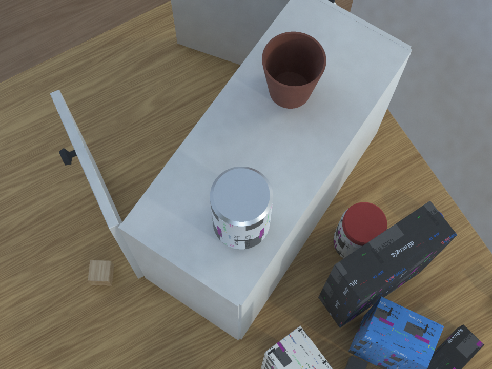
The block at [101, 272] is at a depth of 1.194 m.
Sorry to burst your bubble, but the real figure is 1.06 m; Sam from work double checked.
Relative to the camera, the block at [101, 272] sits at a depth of 1.06 m.
